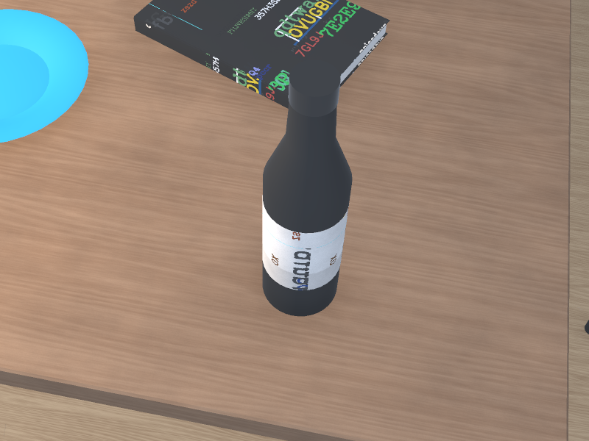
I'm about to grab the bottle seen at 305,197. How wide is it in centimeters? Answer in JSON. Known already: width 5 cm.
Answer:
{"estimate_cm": 5}
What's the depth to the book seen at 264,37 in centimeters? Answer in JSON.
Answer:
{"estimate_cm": 71.3}
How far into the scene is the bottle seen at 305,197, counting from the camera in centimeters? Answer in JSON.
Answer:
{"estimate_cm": 47.5}
